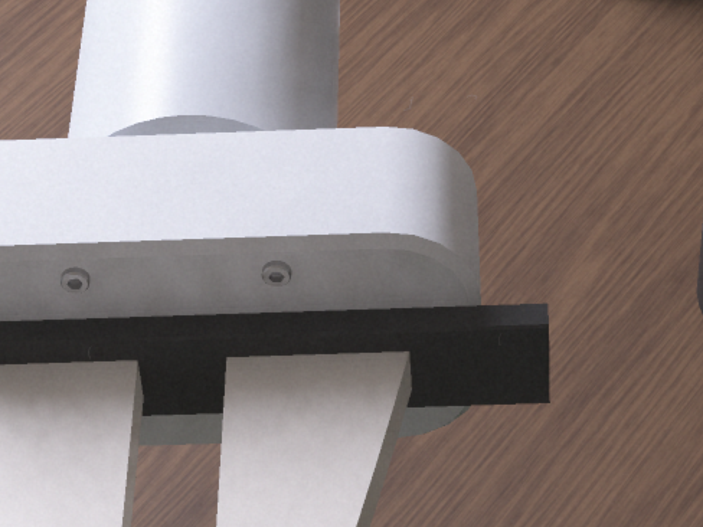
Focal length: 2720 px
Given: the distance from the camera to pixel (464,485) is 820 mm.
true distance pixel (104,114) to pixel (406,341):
72 mm
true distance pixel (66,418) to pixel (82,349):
13 mm
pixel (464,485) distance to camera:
820 mm
